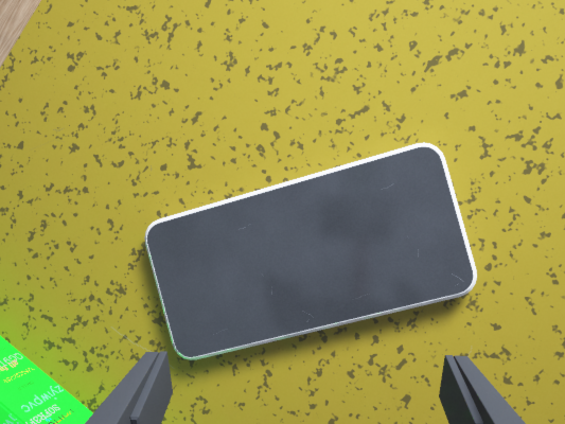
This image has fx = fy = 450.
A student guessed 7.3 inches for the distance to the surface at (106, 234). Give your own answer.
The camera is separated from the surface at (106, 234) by 9.4 inches.
